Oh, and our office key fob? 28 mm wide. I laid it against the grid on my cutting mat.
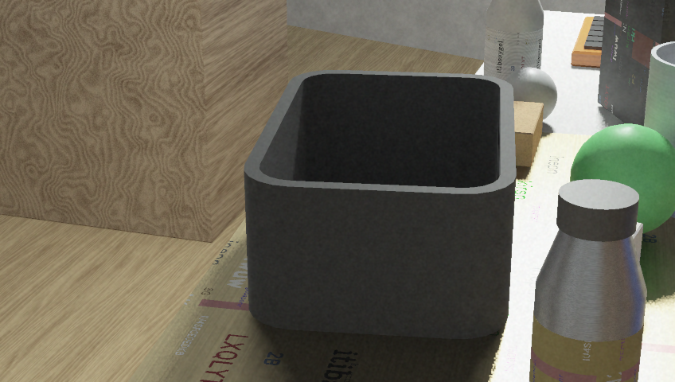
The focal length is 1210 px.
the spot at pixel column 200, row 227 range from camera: 2966 mm.
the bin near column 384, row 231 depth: 598 mm.
